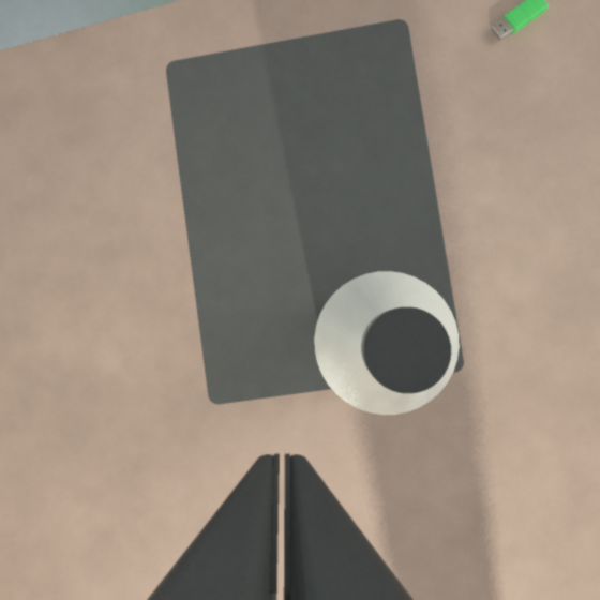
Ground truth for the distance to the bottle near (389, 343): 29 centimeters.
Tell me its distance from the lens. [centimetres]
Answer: 29 centimeters
